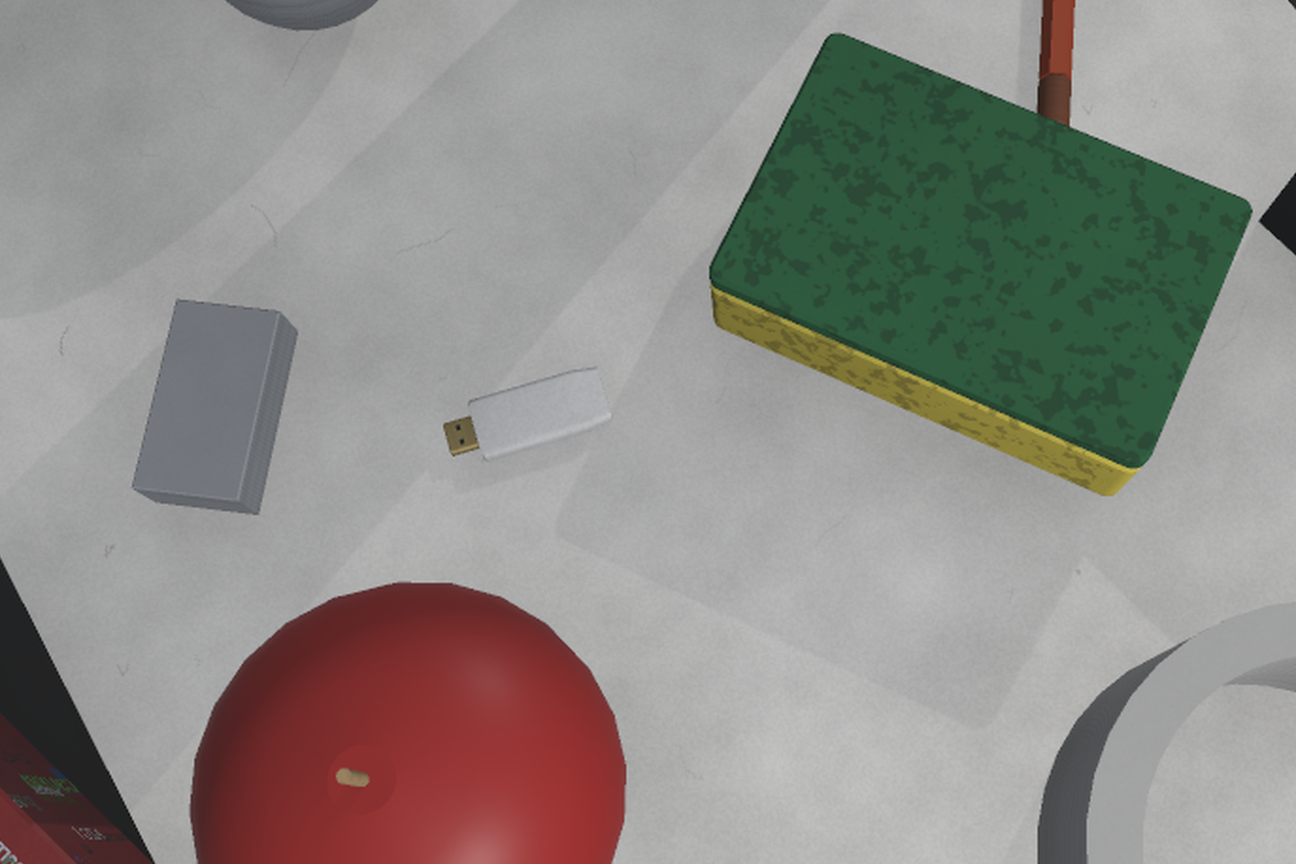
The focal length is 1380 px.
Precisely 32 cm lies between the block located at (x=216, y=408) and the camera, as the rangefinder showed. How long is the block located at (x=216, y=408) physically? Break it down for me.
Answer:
Distance from the camera ≈ 32.0 cm (your figure)
Edge pixels: (194, 506), (237, 305)
Span in pixels = √((237 - 194)² + (506 - 305)²) = 206 px
Actual span = distance from the camera × span in pixels / focal length = 32.0 × 206 / 1380 = 4.8 cm
